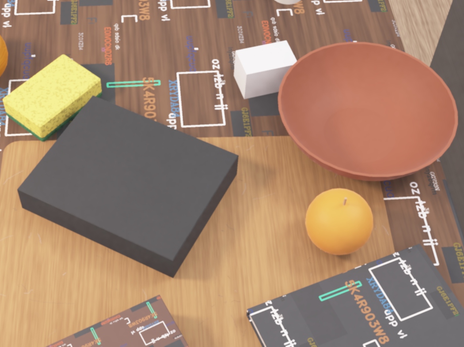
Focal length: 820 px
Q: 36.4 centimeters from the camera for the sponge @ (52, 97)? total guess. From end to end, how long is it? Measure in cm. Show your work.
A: Distance ≈ 90.5 cm
Opposite edges: (18, 124), (86, 69)
Apparent size = sqrt((86 - 18)^2 + (124 - 69)^2) = 87 px
Actual size = distance * apparent size / focal length = 90.5 * 87 / 820 = 9.6 cm
